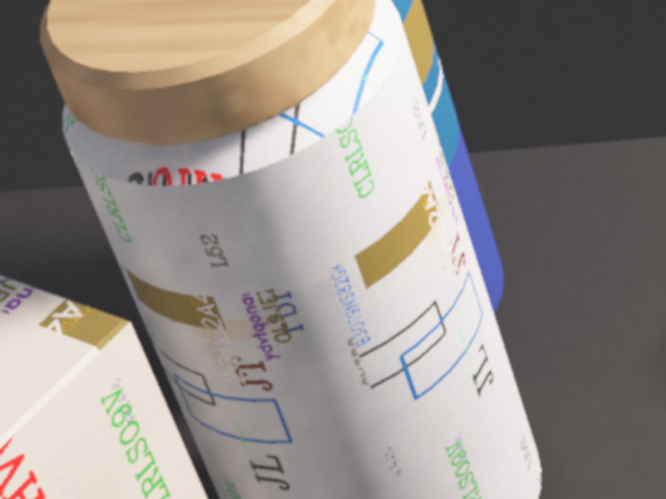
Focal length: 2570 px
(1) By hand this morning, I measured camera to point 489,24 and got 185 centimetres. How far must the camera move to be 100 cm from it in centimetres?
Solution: That would be 85 cm.
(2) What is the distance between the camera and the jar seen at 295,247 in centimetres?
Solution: The camera depth at the jar seen at 295,247 is 42.6 cm.
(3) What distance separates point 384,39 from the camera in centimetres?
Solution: The range from the camera to point 384,39 is 43 cm.
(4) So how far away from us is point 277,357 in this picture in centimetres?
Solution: Point 277,357 sits 44 cm from the camera.
